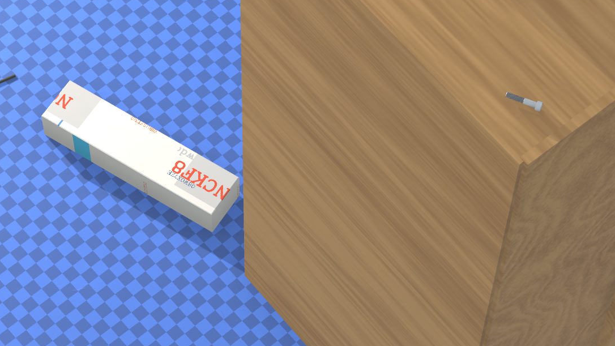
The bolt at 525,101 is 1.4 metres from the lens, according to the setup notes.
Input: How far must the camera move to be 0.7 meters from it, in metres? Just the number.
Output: 0.7
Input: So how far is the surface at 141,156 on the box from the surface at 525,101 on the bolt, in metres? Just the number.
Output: 0.73
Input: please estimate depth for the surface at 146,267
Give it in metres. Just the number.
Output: 2.05
